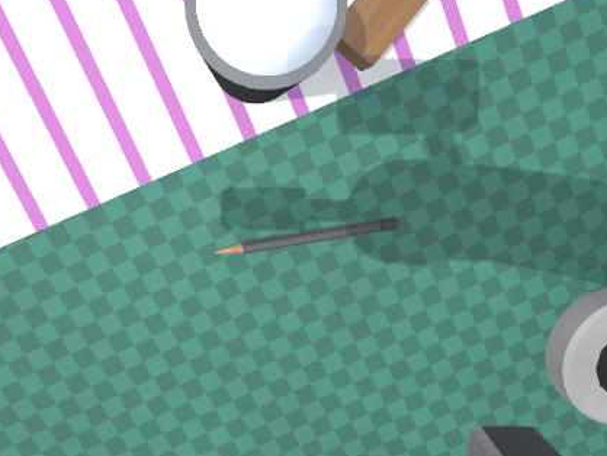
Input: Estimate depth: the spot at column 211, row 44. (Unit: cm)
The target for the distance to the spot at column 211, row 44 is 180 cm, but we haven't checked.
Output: 14.4 cm
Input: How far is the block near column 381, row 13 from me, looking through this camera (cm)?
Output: 25.2 cm
